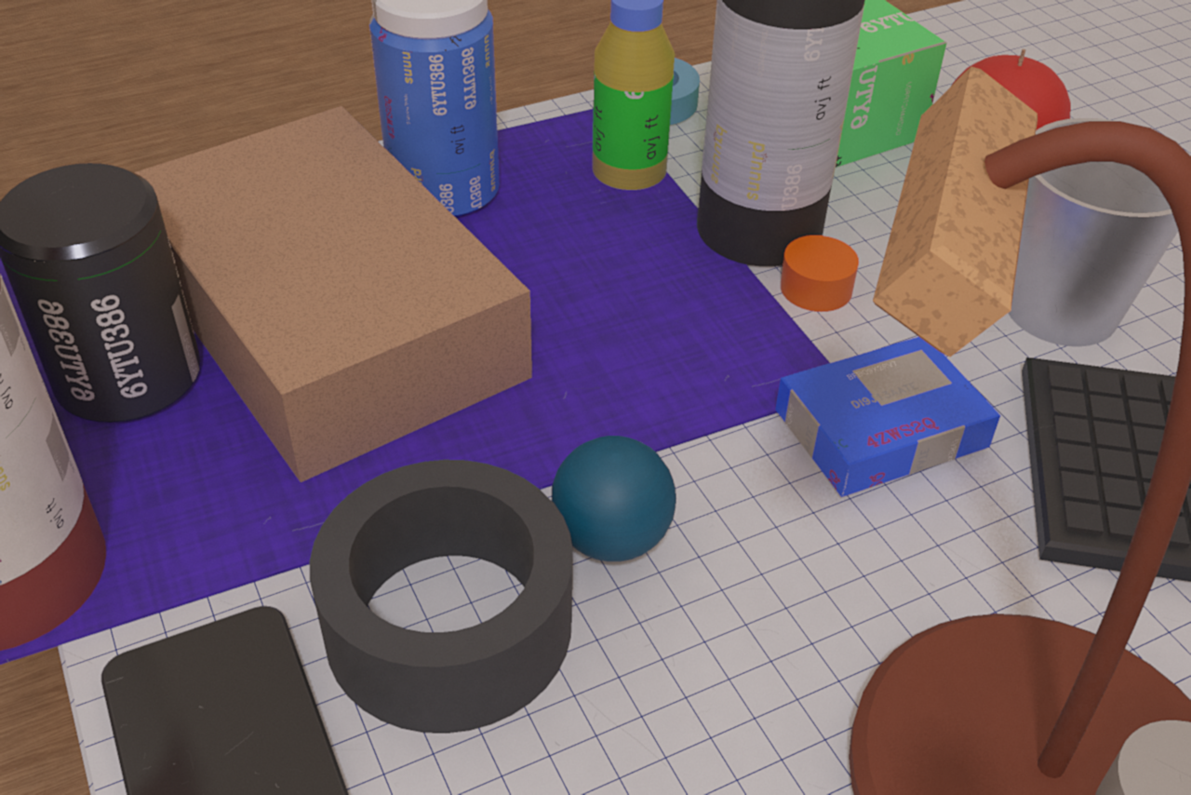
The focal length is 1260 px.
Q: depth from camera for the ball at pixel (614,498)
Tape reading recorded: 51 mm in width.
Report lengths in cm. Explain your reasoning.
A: Real size = 5.1 cm (from the question)
Edge pixels: (565, 521), (670, 472)
Size in pixels = √((670 - 565)² + (521 - 472)²) = 116 px
Distance from the camera = focal length · real size / size in pixels = 1260 · 5.1 / 116 = 55.4 cm
